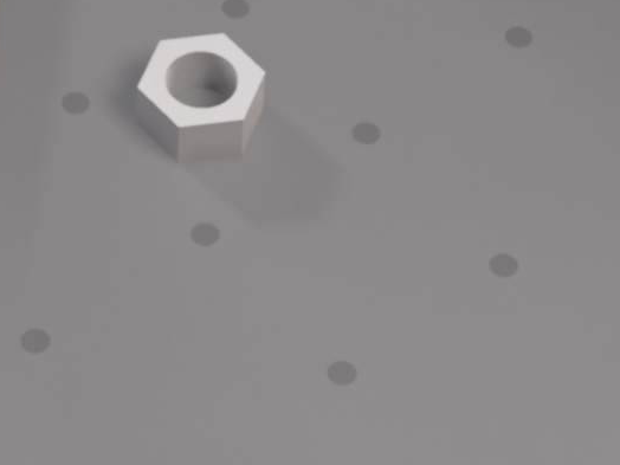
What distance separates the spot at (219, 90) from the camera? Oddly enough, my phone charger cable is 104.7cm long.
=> 75.9cm.
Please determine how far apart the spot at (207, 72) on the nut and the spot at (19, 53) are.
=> 4.5cm
